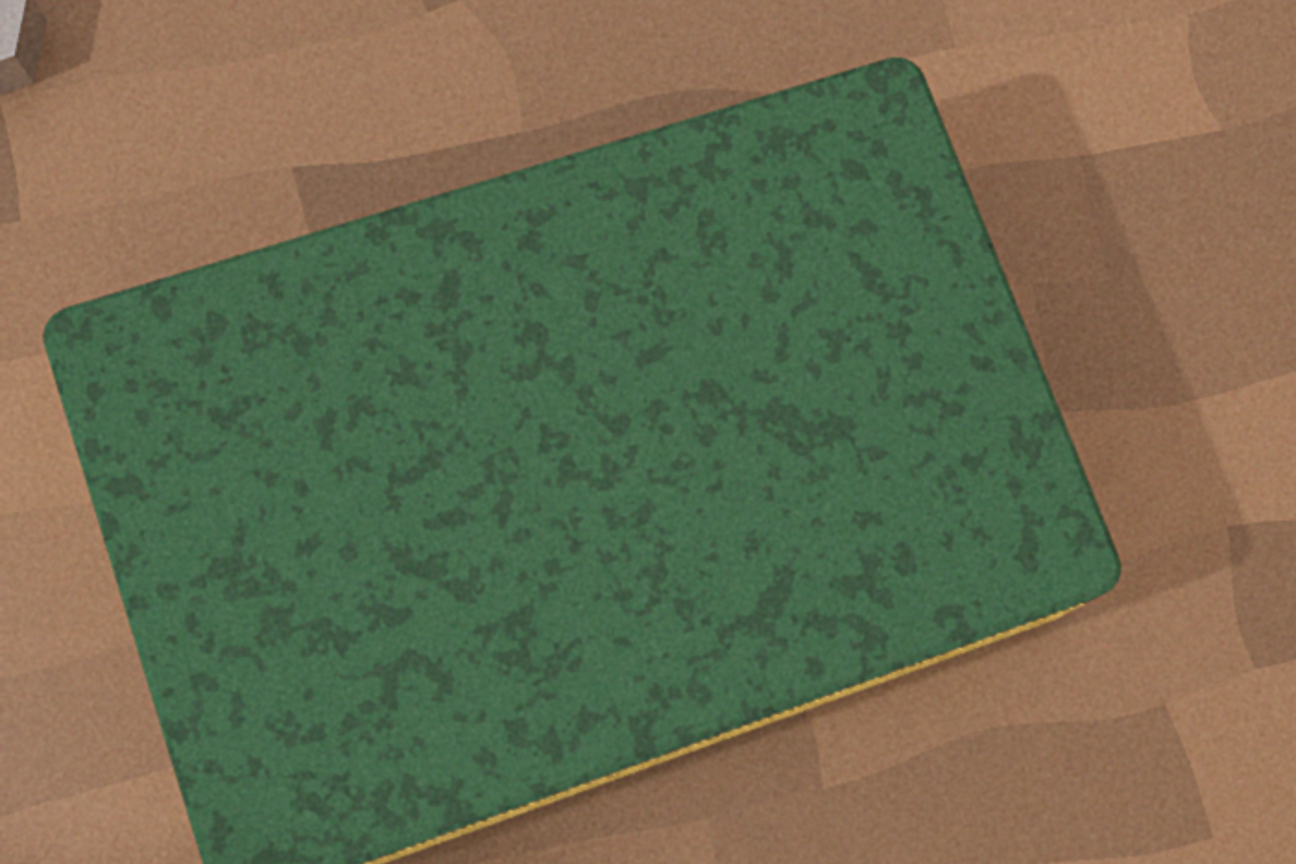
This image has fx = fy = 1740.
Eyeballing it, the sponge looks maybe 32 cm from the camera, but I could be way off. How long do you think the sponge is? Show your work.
Distance ≈ 20.2 cm
Edges: (129, 617), (1031, 341)
Apparent span = √((1031 - 129)² + (617 - 341)²) = 943 px
Actual span = distance × apparent span / focal length = 20.2 × 943 / 1740 = 10.9 cm
